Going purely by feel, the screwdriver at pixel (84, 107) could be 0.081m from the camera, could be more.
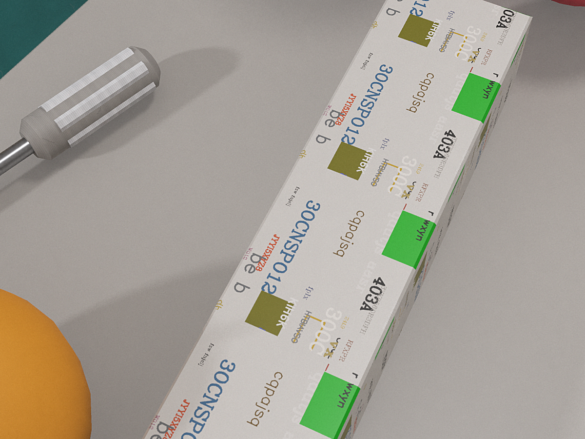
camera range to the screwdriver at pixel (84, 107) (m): 0.32
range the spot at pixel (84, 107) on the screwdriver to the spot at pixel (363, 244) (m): 0.109
